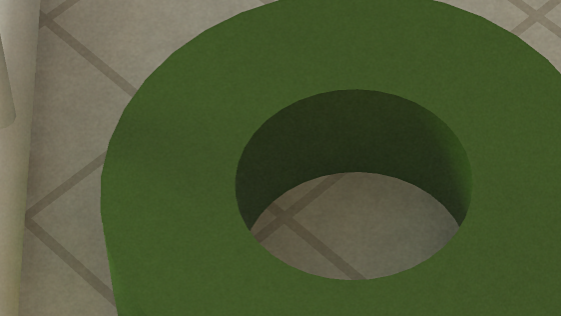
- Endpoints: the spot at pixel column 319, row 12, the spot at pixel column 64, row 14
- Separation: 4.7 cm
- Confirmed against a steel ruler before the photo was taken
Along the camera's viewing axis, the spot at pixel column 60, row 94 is 36 cm out.
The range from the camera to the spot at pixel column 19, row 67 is 35 cm.
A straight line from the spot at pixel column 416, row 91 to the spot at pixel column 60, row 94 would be 5.8 cm long.
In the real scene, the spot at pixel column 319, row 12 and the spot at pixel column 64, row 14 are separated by 4.7 cm, point to point.
